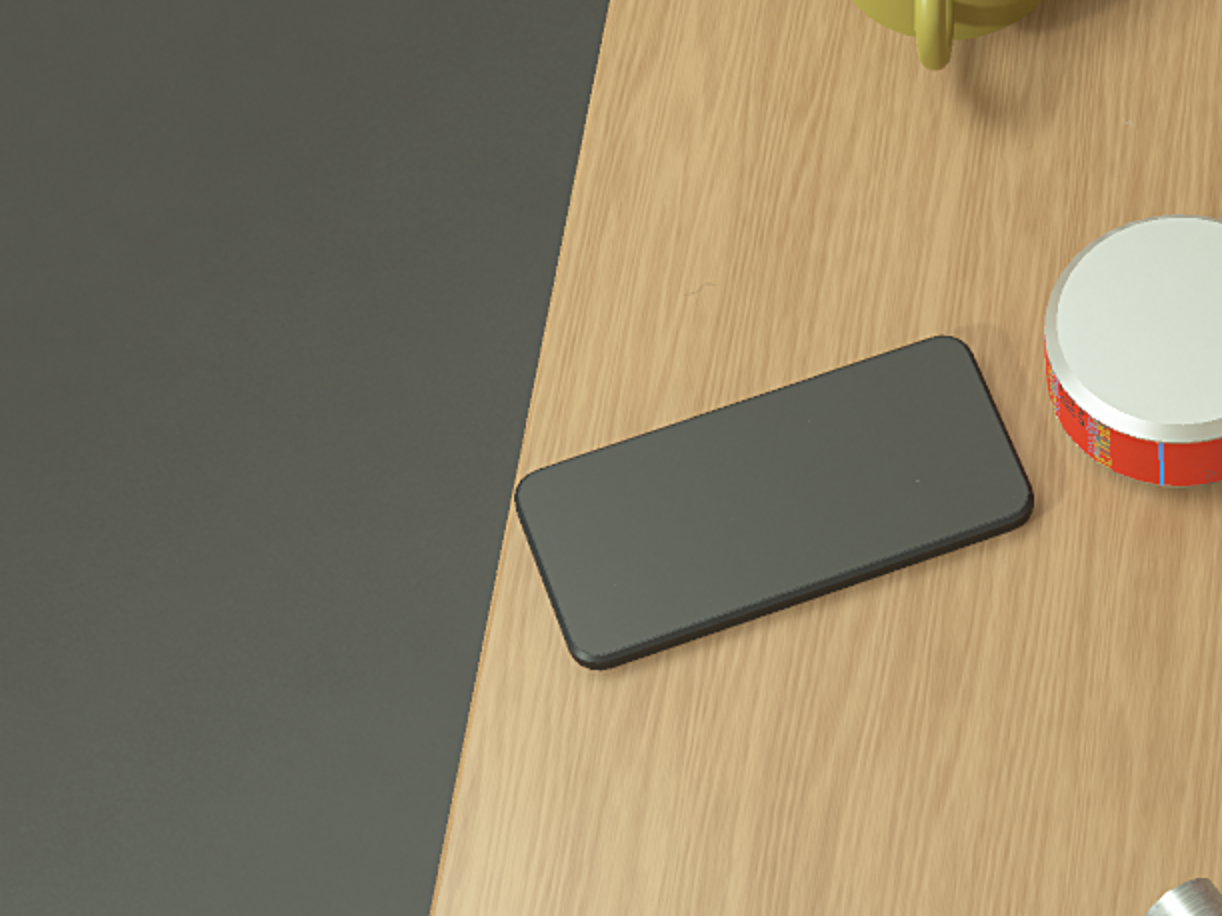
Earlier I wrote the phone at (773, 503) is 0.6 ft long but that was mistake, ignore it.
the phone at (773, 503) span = 0.5 ft
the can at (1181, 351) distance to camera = 5.6 ft
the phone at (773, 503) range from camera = 5.6 ft
